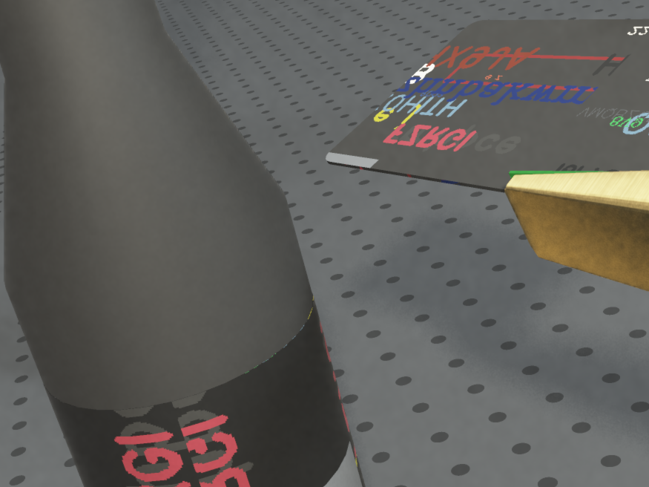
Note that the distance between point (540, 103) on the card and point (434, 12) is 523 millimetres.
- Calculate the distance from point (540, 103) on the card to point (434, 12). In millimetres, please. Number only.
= 523
